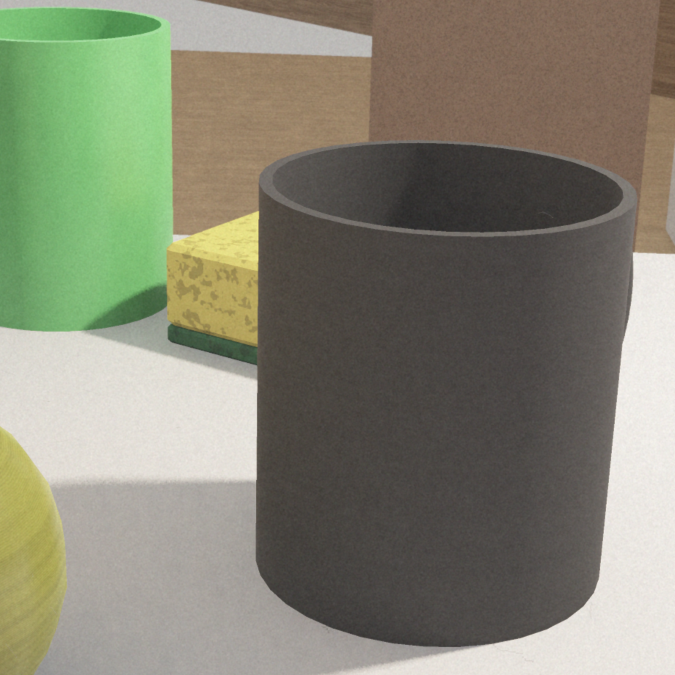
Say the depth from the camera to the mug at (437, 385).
About 12.2 inches
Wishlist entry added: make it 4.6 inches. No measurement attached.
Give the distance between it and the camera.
About 12.2 inches
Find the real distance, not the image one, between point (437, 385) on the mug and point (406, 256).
About 1.1 inches
